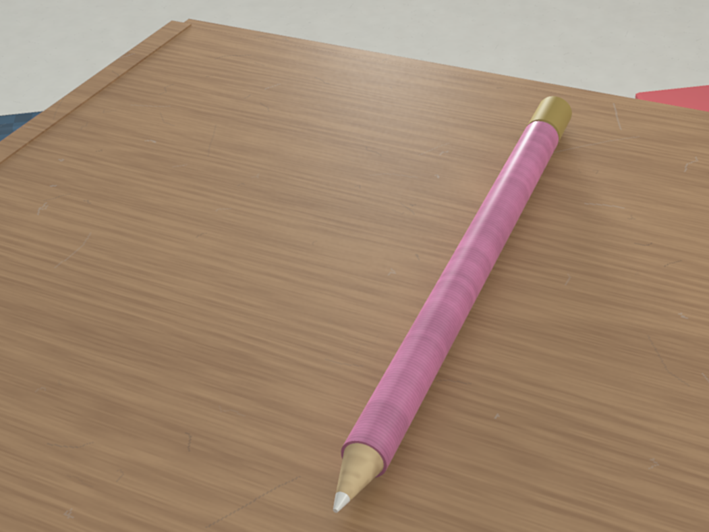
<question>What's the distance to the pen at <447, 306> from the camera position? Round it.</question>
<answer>Approx. 22 cm.</answer>
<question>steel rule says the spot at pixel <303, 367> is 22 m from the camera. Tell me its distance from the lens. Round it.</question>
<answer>That 22 m doesn't fit this picture. I'd estimate 22 cm.</answer>
